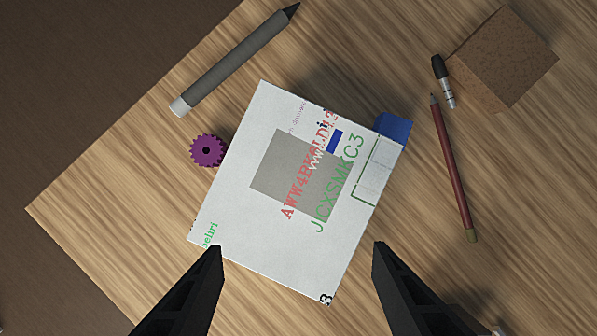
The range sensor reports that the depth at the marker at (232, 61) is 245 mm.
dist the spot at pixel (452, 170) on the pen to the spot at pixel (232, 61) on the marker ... 218 mm
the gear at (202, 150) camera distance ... 240 mm
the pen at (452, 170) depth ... 252 mm
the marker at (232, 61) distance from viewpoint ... 245 mm
